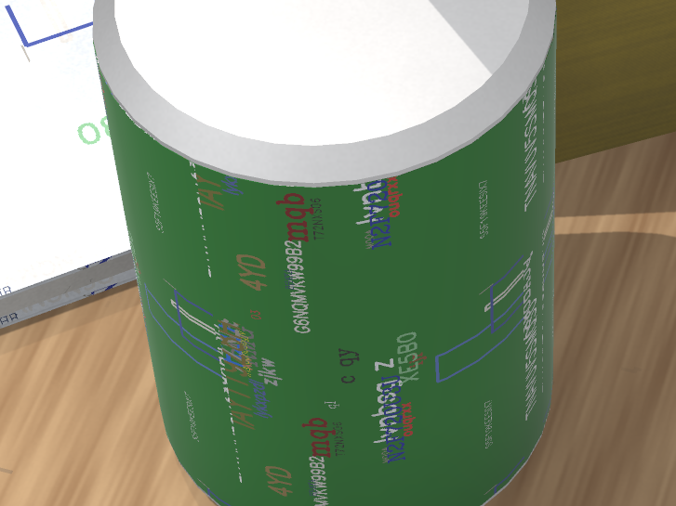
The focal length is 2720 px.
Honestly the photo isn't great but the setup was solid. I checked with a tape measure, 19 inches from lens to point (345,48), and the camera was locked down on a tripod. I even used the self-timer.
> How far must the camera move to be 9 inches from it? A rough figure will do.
10 inches
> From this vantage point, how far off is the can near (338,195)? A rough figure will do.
~19 inches
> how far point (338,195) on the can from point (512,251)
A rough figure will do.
~2 inches
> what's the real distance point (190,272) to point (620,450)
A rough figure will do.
~5 inches
